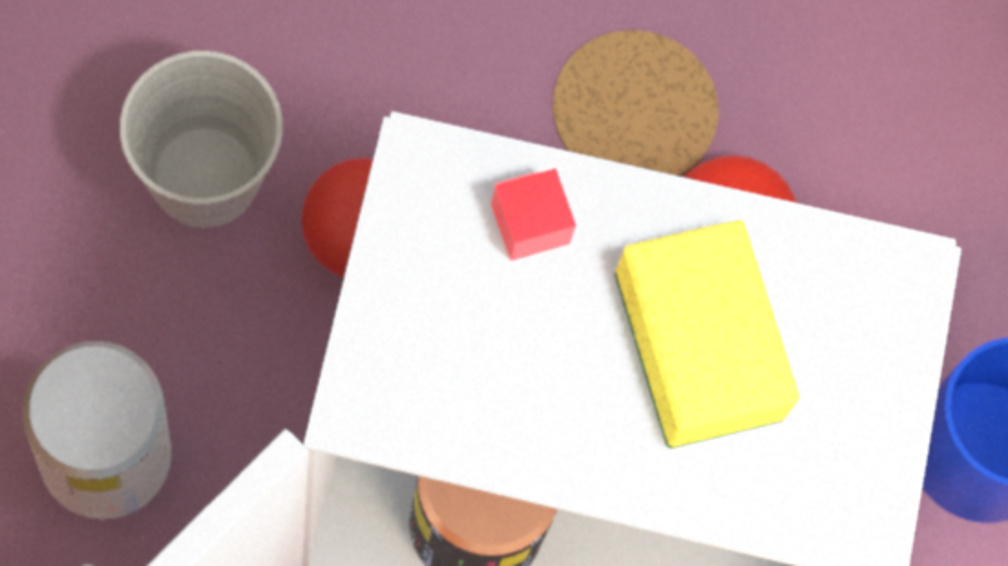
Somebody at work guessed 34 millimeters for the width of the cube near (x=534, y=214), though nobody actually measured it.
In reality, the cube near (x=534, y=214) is 33 millimeters wide.
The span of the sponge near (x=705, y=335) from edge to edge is 60 millimeters.
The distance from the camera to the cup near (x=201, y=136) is 1575 millimeters.
